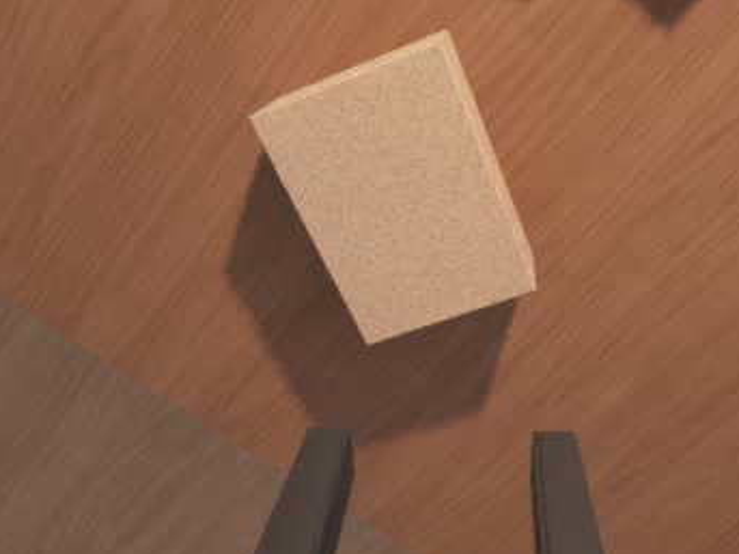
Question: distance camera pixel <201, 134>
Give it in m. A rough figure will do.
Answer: About 0.39 m.

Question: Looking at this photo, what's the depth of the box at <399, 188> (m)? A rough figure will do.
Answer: Roughly 0.33 m from the viewpoint.

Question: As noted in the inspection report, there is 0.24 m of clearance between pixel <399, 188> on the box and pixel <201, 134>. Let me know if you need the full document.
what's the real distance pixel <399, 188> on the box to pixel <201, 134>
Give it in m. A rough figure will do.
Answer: The stated value is 0.24 m.

